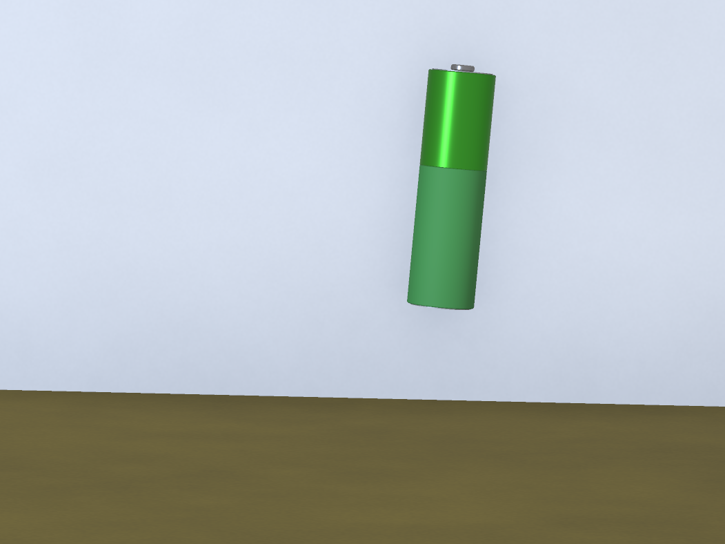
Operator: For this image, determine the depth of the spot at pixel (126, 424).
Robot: approx. 55.2cm
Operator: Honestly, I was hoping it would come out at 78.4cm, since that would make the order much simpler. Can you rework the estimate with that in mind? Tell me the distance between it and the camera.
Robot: approx. 55.2cm
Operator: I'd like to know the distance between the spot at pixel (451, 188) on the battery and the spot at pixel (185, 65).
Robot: approx. 6.4cm
